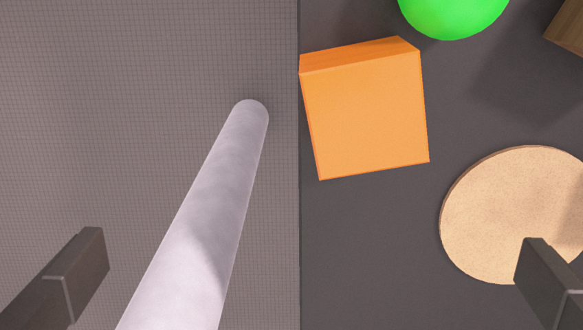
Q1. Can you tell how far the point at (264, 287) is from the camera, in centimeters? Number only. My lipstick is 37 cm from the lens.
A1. 125.8

